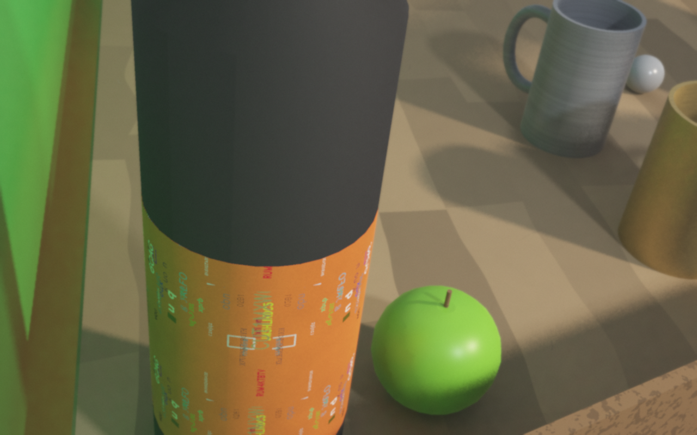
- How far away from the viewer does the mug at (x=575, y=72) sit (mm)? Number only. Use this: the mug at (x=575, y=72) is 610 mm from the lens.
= 610
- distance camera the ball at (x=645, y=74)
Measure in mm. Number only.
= 725
